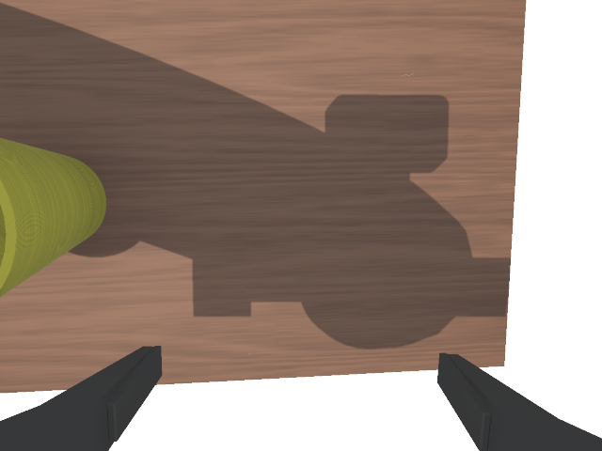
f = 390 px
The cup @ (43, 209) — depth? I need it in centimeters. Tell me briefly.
Approximately 13.3 cm.
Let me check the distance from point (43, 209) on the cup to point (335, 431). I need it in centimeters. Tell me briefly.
About 19.2 cm.
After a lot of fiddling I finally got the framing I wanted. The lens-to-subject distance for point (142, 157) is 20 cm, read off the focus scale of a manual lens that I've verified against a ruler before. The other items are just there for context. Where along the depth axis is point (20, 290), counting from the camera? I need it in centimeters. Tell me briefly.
20.7 cm.
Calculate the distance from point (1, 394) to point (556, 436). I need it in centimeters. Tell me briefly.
I get 26.5 cm.
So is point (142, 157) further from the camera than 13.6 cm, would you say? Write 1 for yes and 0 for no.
1
